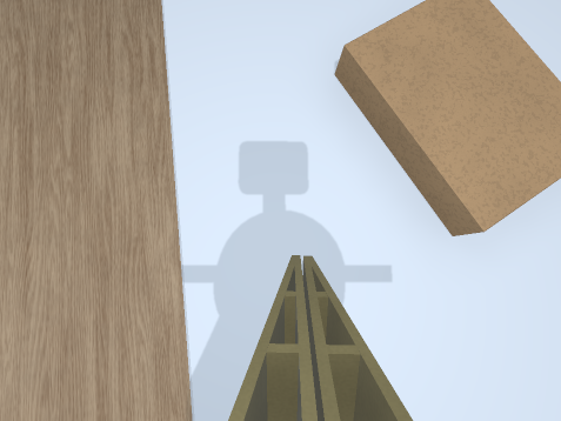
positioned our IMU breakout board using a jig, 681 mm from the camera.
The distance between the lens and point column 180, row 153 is 208 mm.
